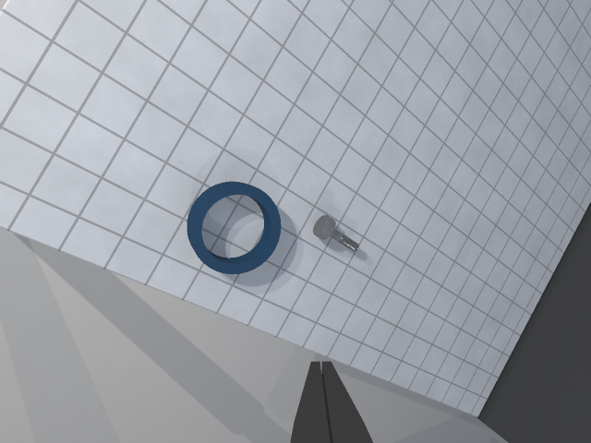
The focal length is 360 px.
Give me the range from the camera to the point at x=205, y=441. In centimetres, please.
~144.7cm.
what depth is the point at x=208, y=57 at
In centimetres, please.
~37.1cm.
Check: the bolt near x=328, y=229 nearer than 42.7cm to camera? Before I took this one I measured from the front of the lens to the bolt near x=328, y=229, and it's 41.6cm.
Yes.
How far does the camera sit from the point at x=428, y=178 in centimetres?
~49.7cm.
